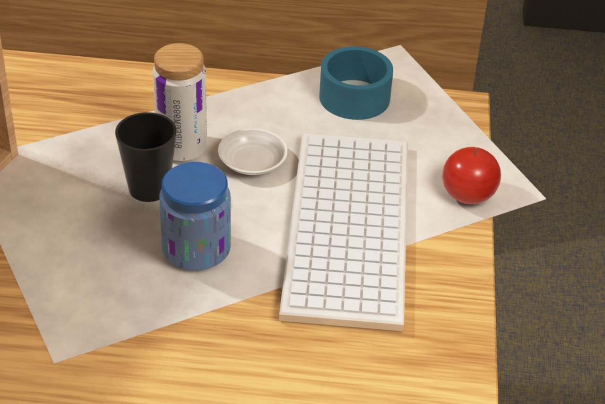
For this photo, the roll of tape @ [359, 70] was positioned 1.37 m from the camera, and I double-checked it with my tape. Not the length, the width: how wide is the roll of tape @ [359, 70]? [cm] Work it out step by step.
Distance: about 137.0 cm (as stated)
Edge pixels: (320, 80), (391, 85)
Apparent size = sqrt((391 - 320)^2 + (85 - 80)^2) = 71 px
Focal length: about 1220 px
True size = distance * apparent size / focal length = 137.0 * 71 / 1220 = 8.0 cm
